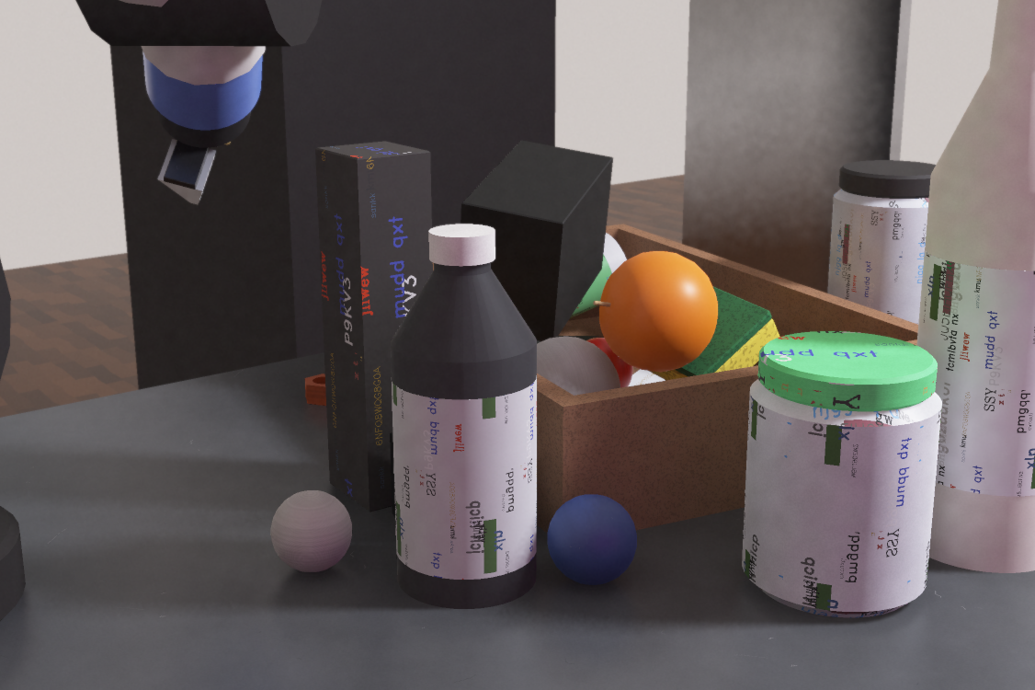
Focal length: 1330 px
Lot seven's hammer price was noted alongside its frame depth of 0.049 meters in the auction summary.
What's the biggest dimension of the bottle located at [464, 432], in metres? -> 0.177
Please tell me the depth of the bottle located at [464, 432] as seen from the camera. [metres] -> 0.592
